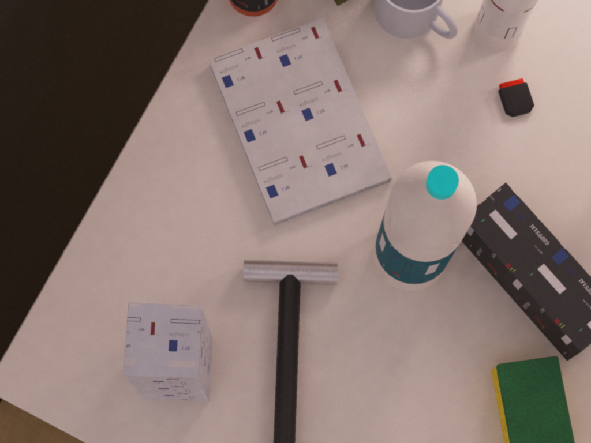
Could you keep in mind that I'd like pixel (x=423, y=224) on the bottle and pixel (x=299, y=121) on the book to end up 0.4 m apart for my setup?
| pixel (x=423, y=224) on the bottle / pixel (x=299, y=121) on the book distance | 0.3 m |
